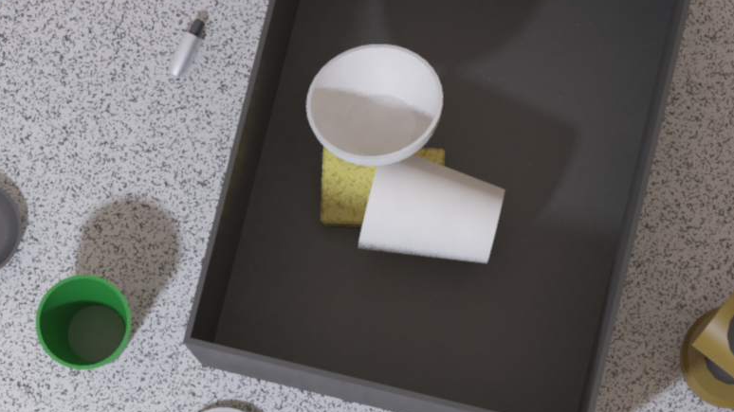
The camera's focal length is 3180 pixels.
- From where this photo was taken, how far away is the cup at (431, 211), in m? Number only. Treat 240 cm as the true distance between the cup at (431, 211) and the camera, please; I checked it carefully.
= 2.4
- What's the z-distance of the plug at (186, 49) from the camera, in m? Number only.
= 2.51
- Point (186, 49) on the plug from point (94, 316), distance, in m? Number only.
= 0.22
